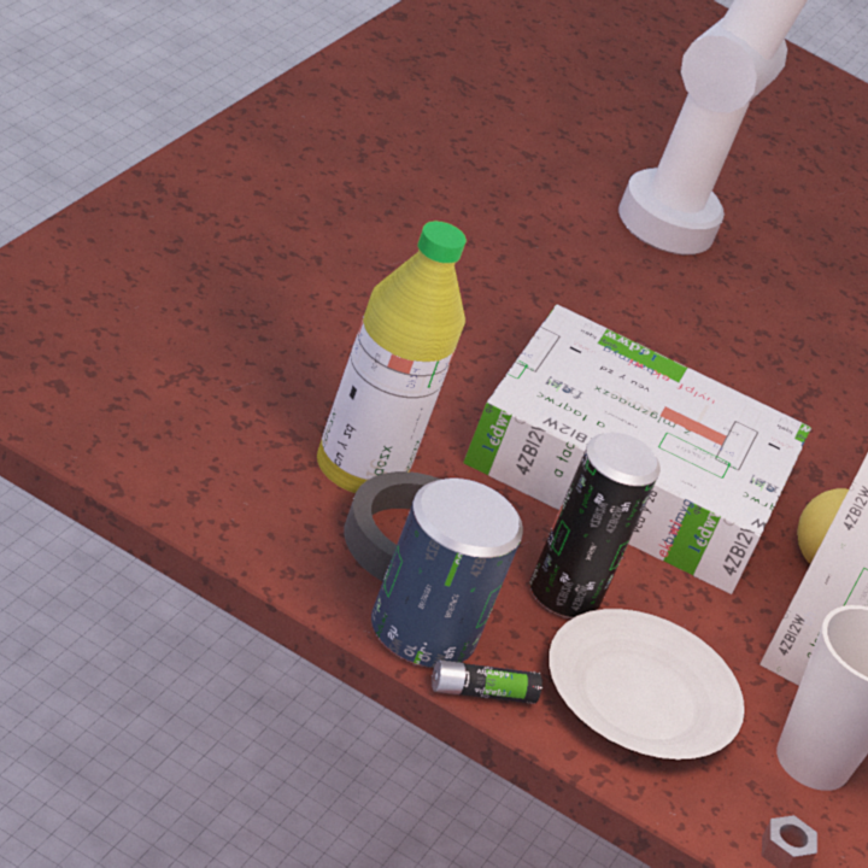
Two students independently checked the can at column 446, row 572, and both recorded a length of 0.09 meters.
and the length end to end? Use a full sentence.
Along its longest axis, the can at column 446, row 572 measures 0.09 meters.
